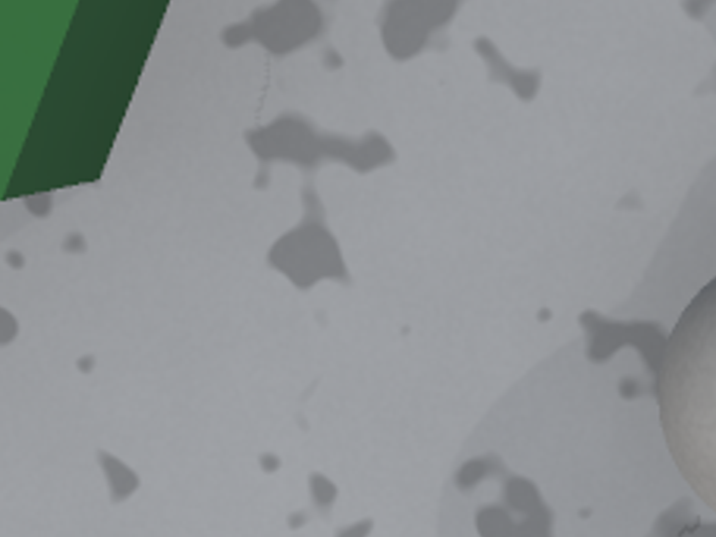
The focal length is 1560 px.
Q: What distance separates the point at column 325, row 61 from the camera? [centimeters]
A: 14.9 cm
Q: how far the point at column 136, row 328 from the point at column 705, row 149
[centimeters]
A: 5.7 cm
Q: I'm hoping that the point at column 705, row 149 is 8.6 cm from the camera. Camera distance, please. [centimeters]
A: 14.8 cm
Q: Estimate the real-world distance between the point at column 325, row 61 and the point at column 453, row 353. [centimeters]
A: 3 cm
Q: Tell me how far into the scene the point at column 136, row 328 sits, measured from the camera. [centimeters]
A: 15.2 cm
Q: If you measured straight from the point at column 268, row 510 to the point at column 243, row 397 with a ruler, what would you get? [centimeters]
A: 1.2 cm
